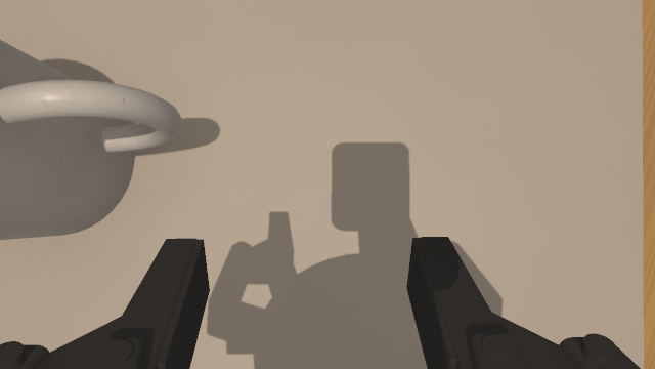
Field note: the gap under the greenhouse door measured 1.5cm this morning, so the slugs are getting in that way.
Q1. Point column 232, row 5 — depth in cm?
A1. I'd estimate 23.4cm.

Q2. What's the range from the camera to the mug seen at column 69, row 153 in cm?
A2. Around 17.3cm.

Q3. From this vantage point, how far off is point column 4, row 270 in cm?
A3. About 22.7cm from the camera.

